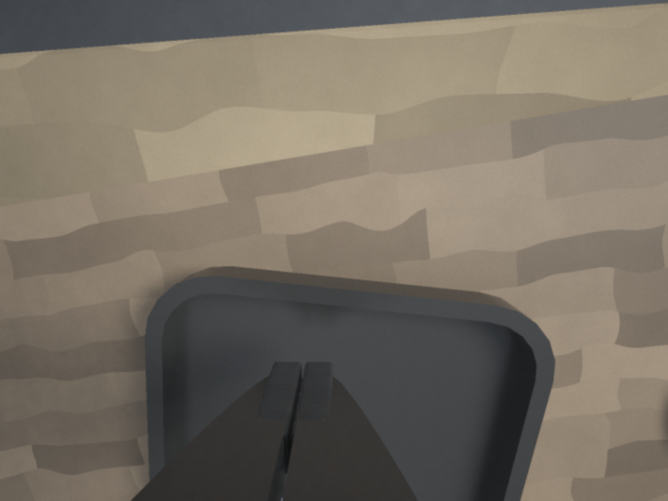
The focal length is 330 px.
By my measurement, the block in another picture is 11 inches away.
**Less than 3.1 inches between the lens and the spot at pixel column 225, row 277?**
No.

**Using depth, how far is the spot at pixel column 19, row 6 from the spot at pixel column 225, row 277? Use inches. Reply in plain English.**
As the crow flies, the spot at pixel column 19, row 6 to the spot at pixel column 225, row 277 is 50 inches.

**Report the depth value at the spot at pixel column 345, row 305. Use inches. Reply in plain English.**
The z-distance from the camera to the spot at pixel column 345, row 305 is 4.7 inches.

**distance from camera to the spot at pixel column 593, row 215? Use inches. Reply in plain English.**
The spot at pixel column 593, row 215 sits 4.8 inches from the camera.

